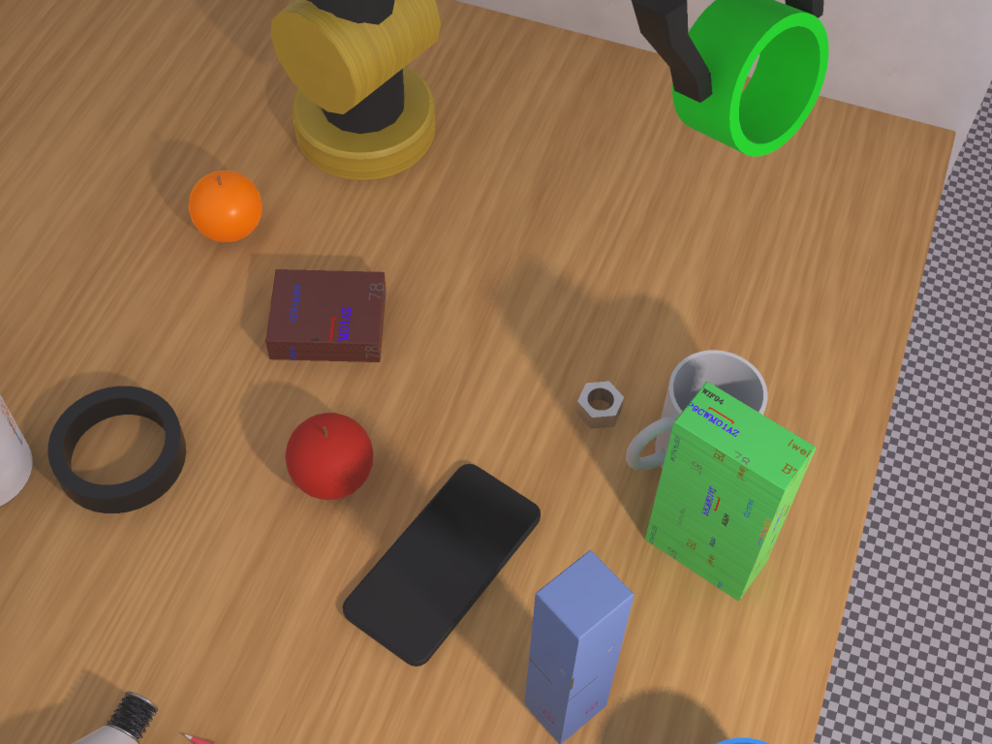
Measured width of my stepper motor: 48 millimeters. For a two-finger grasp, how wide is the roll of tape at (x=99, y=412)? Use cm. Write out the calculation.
Depth ≈ 99.1 cm
Edge pixels: (57, 480), (177, 419)
Size in pixels = √((177 − 57)² + (480 − 419)²) = 135 px
Focal length ≈ 1320 px
Real size = depth × size in pixels / focal length = 99.1 × 135 / 1320 = 10.1 cm
